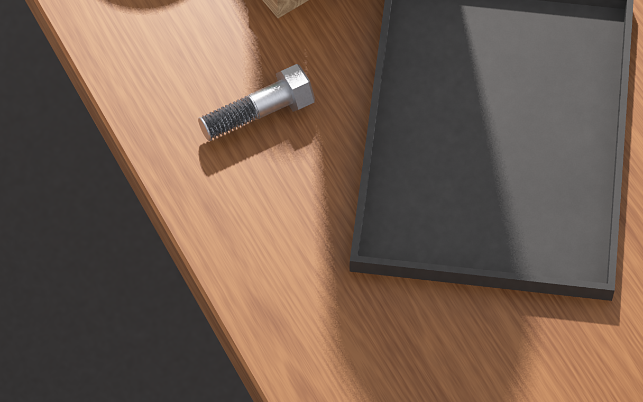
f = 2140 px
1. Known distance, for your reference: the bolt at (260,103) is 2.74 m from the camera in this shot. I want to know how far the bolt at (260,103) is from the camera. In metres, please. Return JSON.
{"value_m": 2.74}
